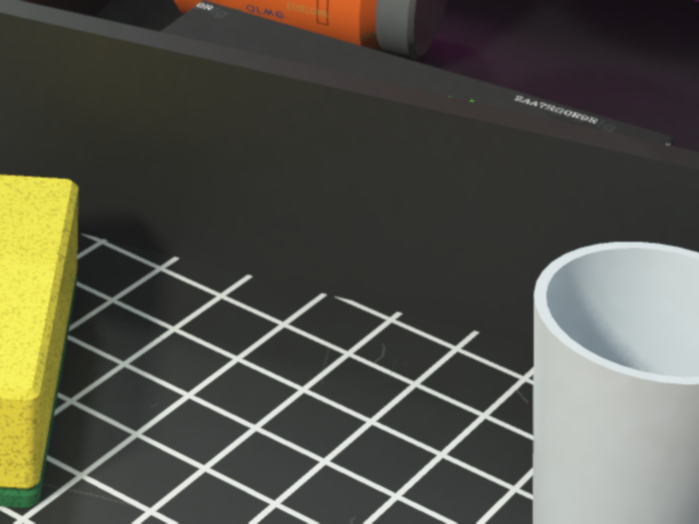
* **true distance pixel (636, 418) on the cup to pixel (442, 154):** 138 mm
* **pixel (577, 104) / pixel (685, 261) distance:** 236 mm
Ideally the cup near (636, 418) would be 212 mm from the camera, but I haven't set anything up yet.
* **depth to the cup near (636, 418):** 507 mm
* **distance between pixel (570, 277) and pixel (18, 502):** 162 mm
